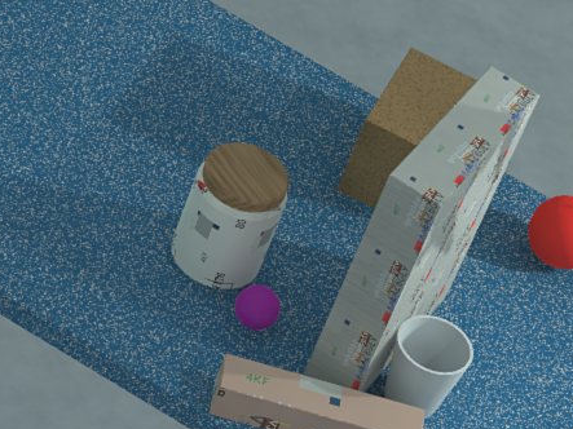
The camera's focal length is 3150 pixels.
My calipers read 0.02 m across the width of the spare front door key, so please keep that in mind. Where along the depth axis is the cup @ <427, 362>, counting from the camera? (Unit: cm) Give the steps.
Real size ~ 6.4 cm
Edge pixels: (394, 348), (457, 379)
Size in pixels = sqrt((457 - 394)**2 + (379 - 348)**2) = 70 px
Distance from the camera = focal length * real size / size in pixels = 3150 * 6.4 / 70 = 288.0 cm
